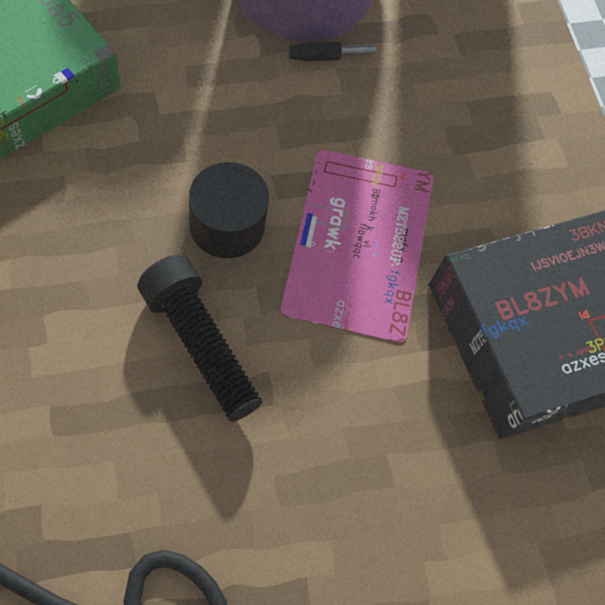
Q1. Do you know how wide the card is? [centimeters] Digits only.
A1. 5.4

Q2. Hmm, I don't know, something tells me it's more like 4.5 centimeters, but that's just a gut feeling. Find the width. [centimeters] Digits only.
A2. 5.4

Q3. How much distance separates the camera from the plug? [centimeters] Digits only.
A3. 41.7

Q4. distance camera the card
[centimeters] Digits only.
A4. 38.2

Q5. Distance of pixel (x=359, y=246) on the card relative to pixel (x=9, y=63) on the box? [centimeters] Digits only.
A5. 17.6

